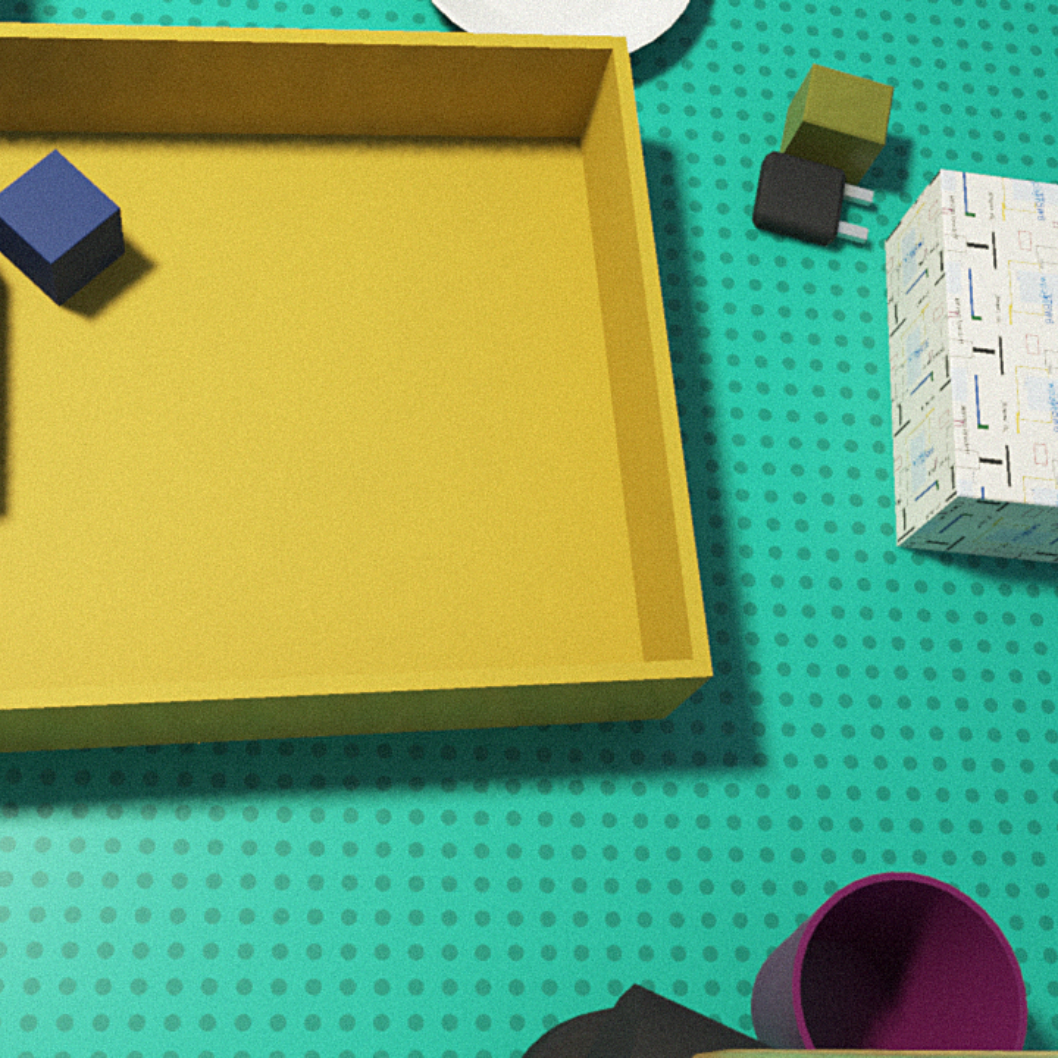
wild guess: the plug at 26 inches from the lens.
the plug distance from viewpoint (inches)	31.6
